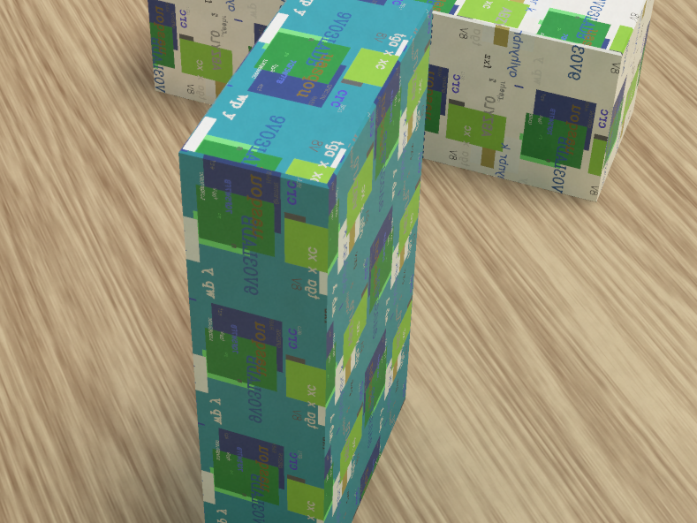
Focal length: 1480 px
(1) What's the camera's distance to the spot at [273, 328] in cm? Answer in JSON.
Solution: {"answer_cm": 39.6}
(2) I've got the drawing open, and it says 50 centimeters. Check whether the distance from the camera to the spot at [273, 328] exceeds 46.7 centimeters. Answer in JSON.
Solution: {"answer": true}
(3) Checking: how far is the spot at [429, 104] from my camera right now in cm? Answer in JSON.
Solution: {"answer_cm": 77}
